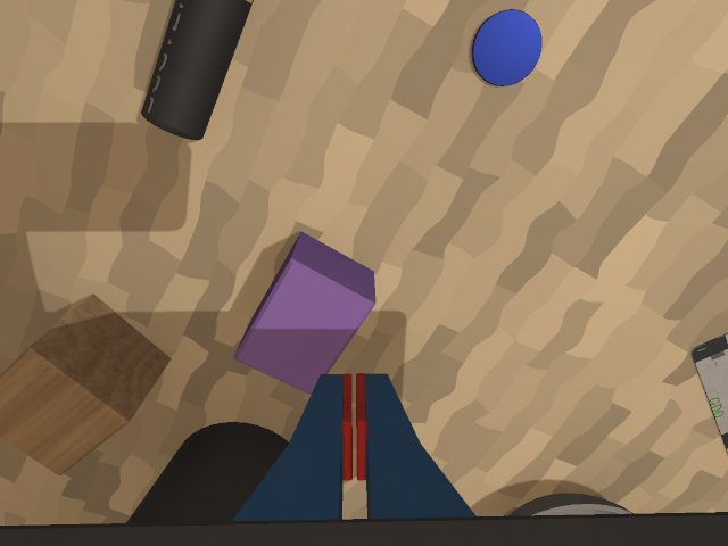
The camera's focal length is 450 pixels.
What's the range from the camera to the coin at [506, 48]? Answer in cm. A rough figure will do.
14 centimetres, roughly.
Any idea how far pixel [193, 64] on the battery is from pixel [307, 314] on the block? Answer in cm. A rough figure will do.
I'd say 8 centimetres.
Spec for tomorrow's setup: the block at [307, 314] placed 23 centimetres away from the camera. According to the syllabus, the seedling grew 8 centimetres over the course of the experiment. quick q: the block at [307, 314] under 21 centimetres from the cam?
yes
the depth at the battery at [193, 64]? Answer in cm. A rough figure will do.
It's roughly 12 centimetres from the lens.
